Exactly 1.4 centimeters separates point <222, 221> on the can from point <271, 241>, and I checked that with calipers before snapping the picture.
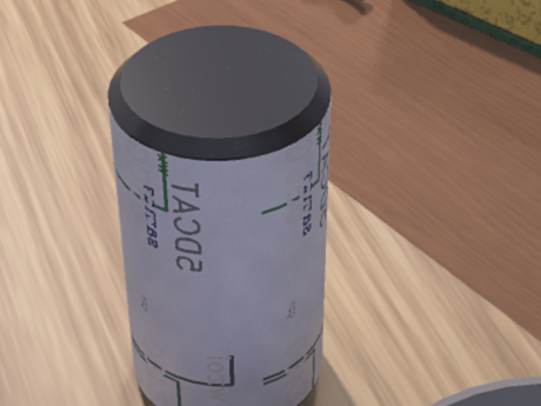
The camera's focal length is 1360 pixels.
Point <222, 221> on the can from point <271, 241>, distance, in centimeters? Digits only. 1.4
